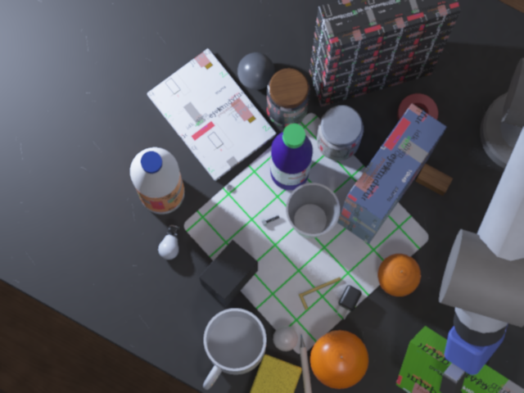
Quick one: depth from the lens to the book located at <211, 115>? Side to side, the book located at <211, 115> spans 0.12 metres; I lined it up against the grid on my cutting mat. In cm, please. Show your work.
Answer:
Real size ≈ 12.0 cm (your figure)
Edges: (181, 138), (241, 90)
Size in pixels = √((241 − 181)² + (138 − 90)²) = 77 px
Focal length ≈ 1280 px
Distance from the camera = focal length × real size ÷ size in pixels = 1280 × 12.0 ÷ 77 = 199.5 cm
